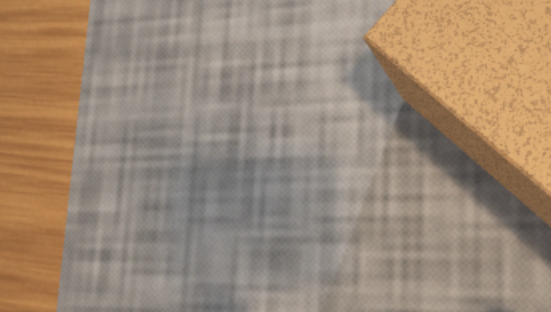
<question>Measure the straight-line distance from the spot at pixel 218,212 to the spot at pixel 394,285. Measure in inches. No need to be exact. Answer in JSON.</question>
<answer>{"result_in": 3}</answer>
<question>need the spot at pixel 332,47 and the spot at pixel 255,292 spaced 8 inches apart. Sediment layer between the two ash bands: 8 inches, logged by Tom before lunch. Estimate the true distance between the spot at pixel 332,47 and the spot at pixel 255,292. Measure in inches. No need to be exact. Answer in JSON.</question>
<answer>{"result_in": 4}</answer>
